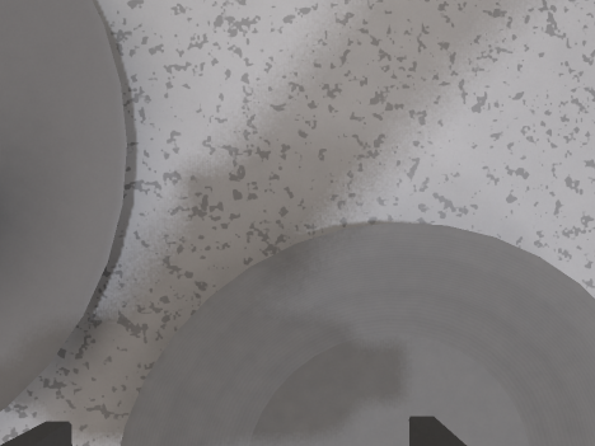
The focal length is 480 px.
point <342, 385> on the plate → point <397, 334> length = 0.03 m
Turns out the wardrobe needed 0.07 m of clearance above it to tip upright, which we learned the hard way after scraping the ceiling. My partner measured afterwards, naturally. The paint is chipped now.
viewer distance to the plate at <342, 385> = 0.18 m
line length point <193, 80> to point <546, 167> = 0.14 m
